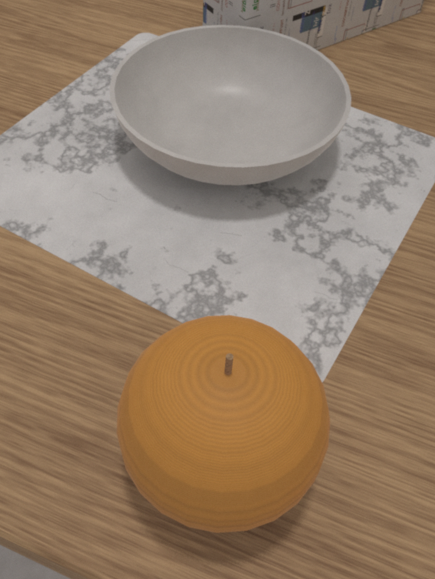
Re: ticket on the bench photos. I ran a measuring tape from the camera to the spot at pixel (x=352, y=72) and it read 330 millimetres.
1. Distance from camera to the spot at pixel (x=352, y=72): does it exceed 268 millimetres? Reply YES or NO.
YES
